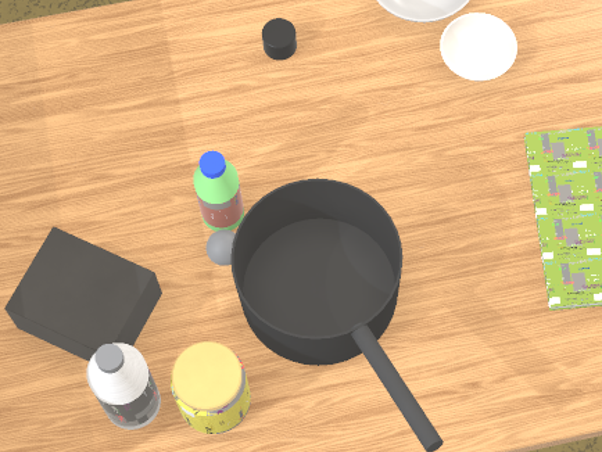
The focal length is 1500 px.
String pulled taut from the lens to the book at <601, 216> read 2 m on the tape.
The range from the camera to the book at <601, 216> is 2 m.
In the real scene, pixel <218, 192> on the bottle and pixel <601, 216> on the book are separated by 0.52 m, point to point.
